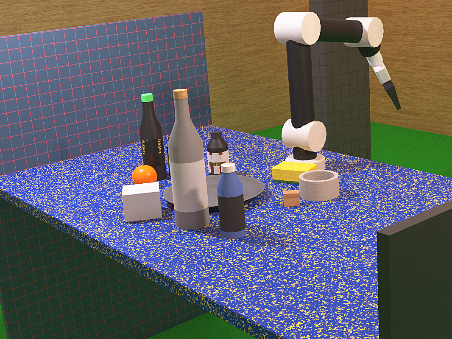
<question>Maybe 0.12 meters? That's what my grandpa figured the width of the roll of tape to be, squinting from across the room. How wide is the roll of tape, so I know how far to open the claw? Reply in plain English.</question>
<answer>Roughly 0.09 meters.</answer>
